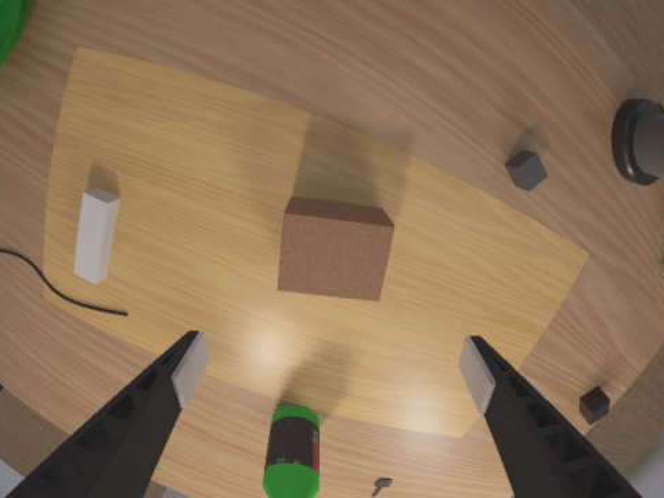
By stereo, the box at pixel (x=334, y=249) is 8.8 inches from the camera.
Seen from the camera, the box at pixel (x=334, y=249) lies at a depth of 8.8 inches.
